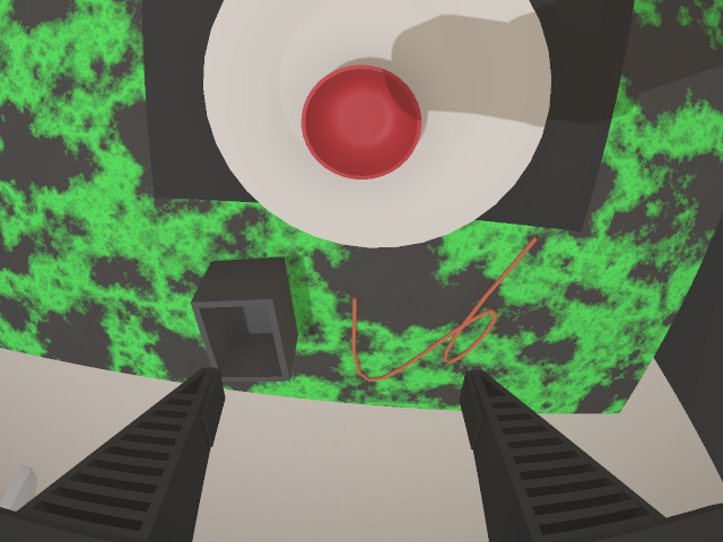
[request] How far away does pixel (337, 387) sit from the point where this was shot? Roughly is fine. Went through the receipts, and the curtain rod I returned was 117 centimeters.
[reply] 52 centimeters
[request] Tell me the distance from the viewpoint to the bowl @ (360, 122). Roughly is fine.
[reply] 36 centimeters
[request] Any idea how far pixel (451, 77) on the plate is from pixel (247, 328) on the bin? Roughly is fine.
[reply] 30 centimeters
